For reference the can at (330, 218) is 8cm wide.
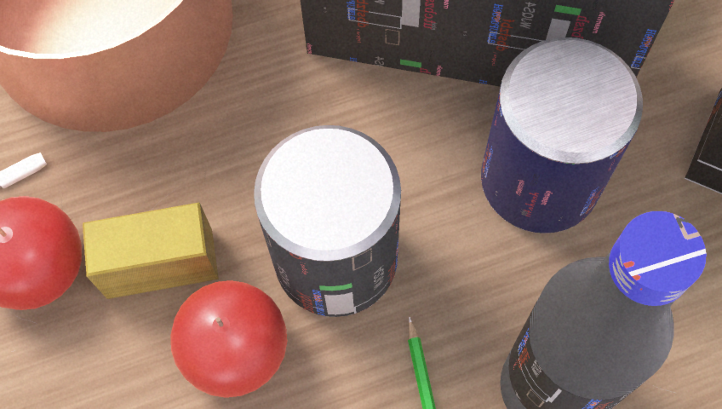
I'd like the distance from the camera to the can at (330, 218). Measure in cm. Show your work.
Real size = 8.0 cm (as stated)
Opposite edges: (259, 221), (398, 221)
Size in pixels = 398 − 259 = 139 px
Focal length ≈ 960 px
Depth = focal length × real size / size in pixels = 960 × 8.0 / 139 = 55.3 cm
